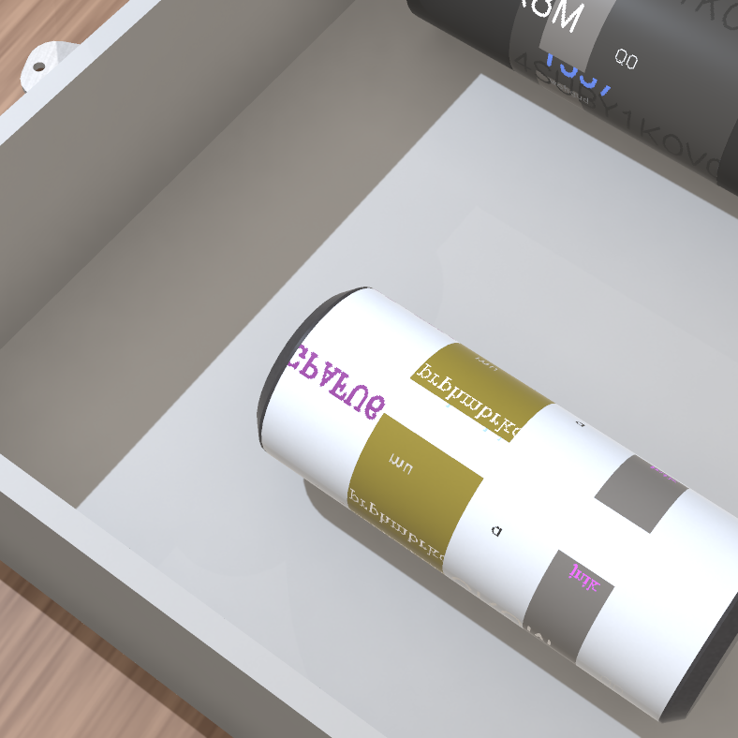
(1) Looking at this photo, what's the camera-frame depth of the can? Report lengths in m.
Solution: 0.366
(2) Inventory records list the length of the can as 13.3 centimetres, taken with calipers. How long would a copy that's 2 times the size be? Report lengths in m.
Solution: 0.266
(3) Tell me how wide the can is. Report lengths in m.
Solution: 0.051
